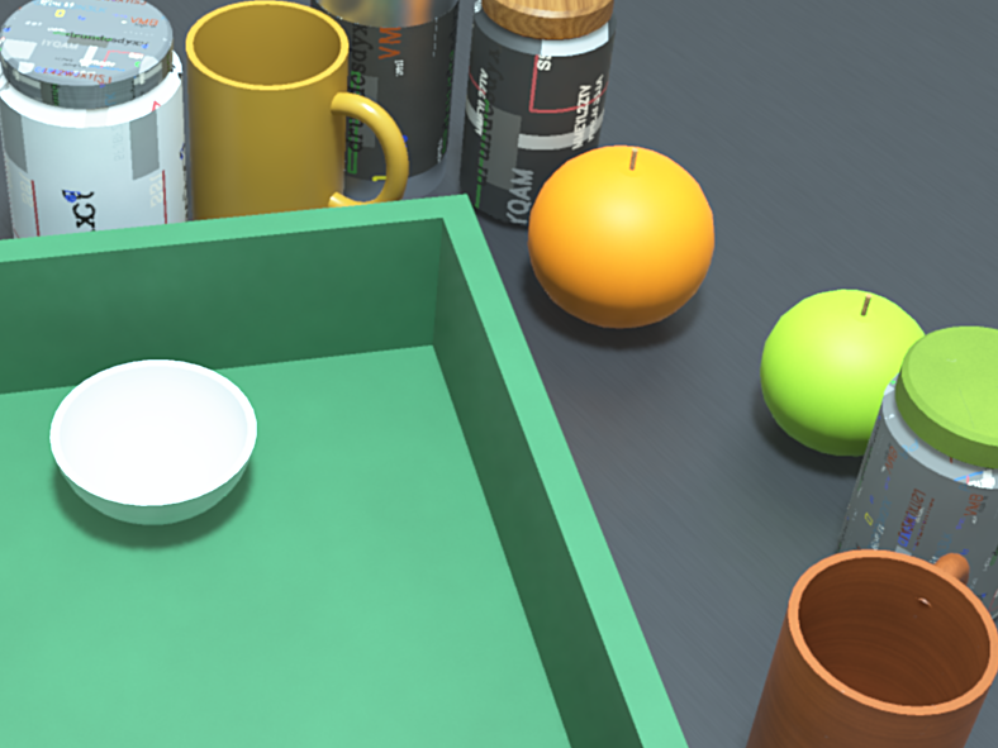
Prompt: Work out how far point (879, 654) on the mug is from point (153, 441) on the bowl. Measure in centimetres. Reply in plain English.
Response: I get 29.9cm.

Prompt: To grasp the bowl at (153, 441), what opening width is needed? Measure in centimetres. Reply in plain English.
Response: It measures about 7.9cm.

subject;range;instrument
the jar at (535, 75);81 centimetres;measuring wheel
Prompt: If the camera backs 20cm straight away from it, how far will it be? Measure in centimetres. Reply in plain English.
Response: Going by the figure you gave, it's 101cm.

